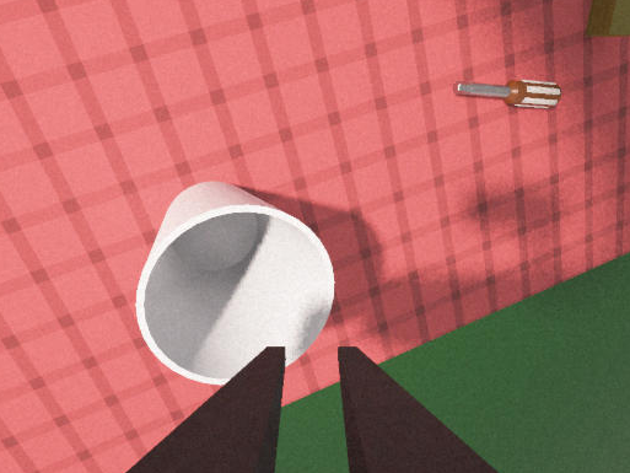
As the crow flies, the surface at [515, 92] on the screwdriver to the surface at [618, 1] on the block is 9 cm.
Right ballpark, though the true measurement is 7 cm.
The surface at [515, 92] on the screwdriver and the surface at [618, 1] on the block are 7 cm apart.
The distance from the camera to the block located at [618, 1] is 25 cm.
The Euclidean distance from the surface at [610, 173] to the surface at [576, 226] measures 4 cm.
